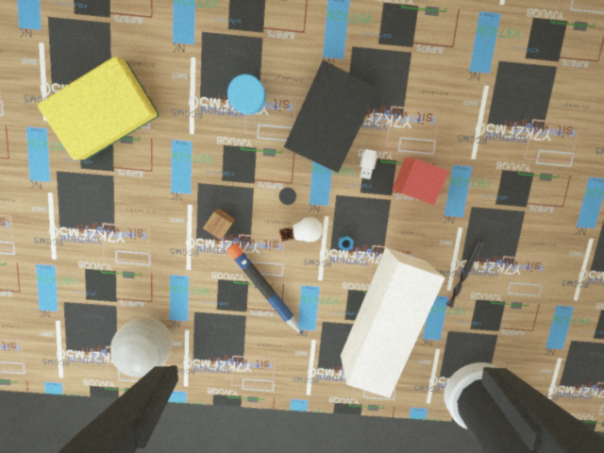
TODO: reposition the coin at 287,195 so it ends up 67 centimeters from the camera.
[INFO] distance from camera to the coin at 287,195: 43 centimeters
